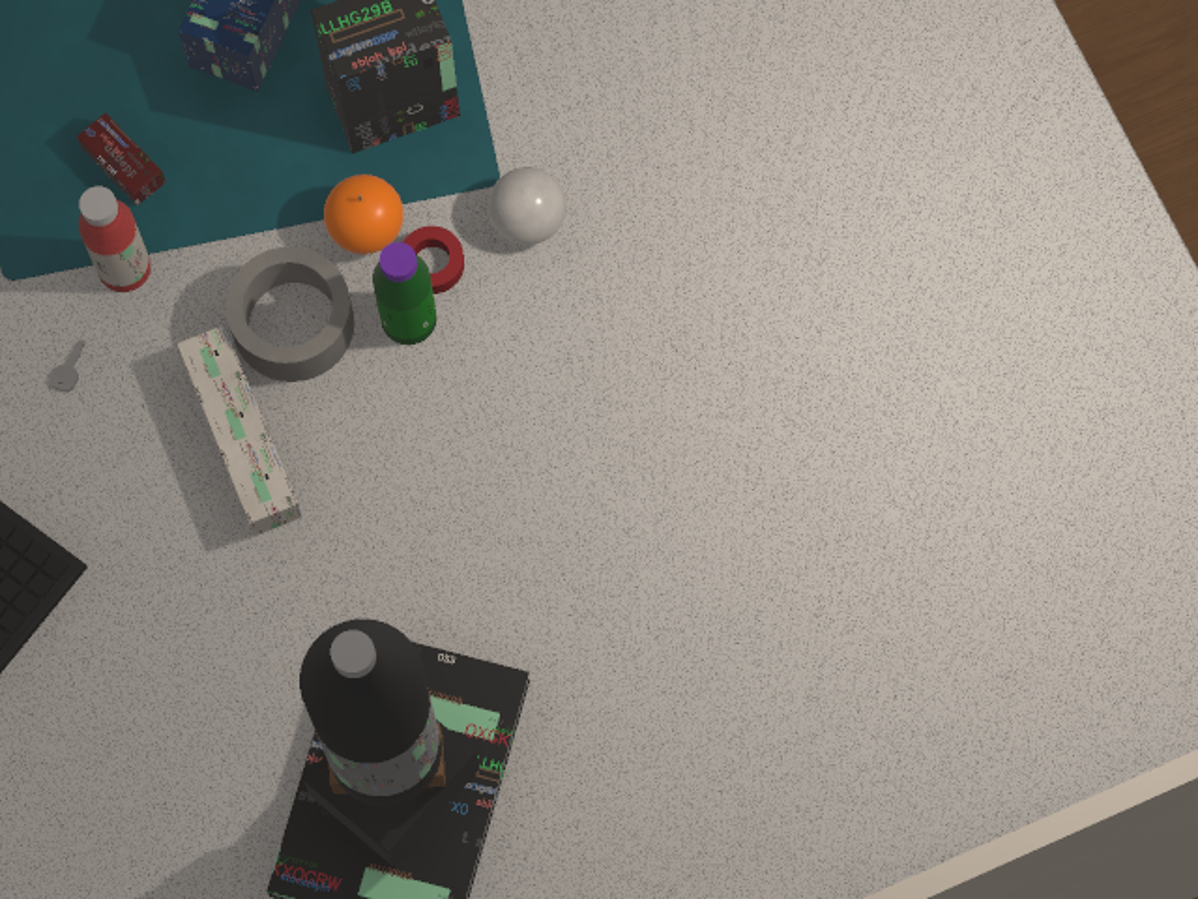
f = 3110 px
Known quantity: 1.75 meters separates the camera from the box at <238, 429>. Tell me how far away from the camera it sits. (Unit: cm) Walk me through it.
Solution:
Distance: about 175.0 cm (given)
So the depth is 175.0 cm.
